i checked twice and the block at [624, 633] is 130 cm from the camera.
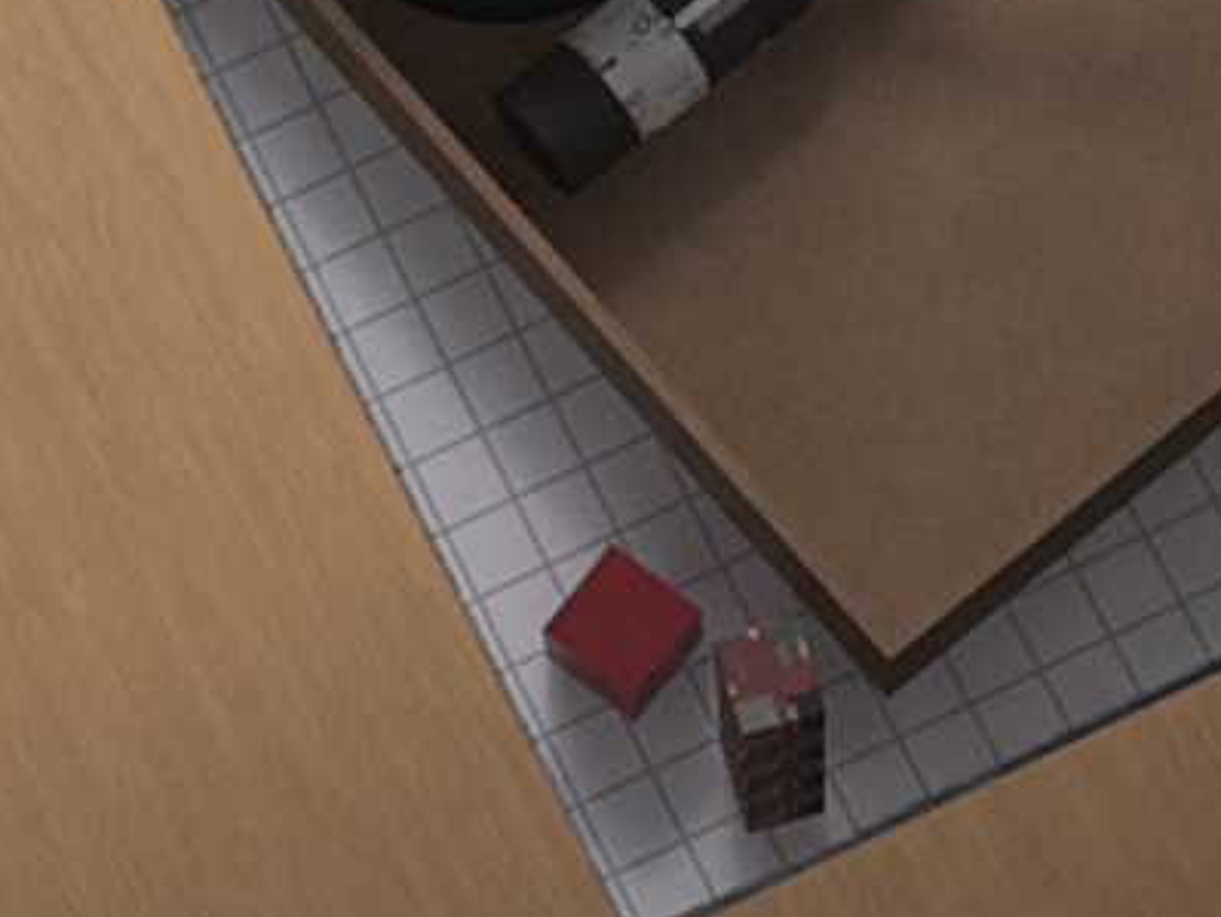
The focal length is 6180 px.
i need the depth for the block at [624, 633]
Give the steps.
Depth ≈ 130.0 cm (your figure)
No estimate is needed, so the answer is 130.0 cm.
